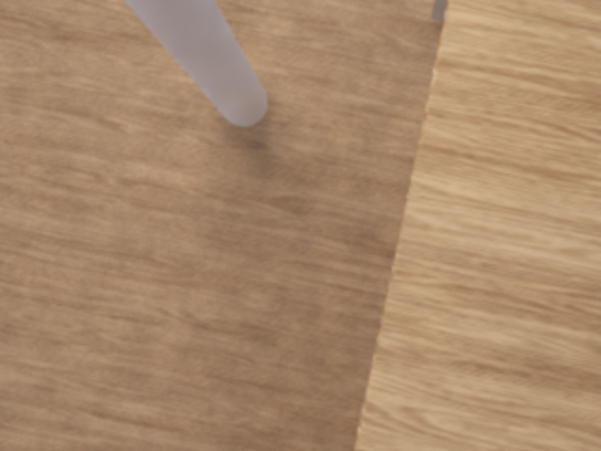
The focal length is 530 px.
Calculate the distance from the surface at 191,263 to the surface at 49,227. It comes to 279 mm.
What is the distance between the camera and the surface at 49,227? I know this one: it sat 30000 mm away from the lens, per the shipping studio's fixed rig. About 1098 mm, going by the photo. Is 30000 mm a typo?
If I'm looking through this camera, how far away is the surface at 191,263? The camera is 1051 mm from the surface at 191,263.
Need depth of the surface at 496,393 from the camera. I'd estimate 345 mm.
